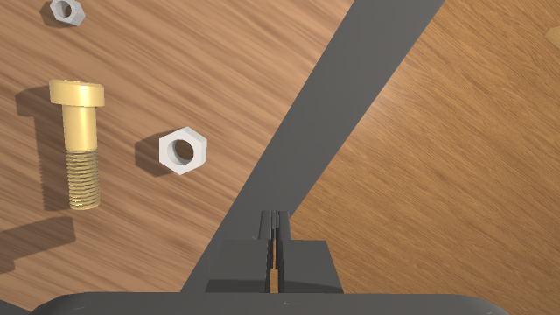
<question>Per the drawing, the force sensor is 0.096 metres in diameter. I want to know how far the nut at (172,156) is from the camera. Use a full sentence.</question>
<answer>The distance from the camera to the nut at (172,156) is 0.203 metres.</answer>
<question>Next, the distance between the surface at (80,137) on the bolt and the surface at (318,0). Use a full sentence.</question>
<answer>The distance from the surface at (80,137) on the bolt to the surface at (318,0) is 0.204 metres.</answer>
